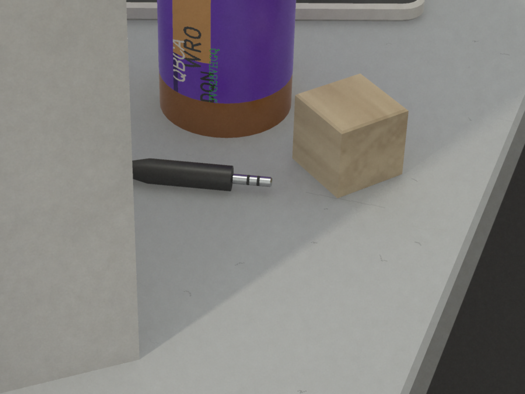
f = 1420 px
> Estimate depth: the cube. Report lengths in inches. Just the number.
18.8
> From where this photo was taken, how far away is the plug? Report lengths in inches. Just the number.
19.2
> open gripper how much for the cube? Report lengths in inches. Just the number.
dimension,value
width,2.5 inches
2.5
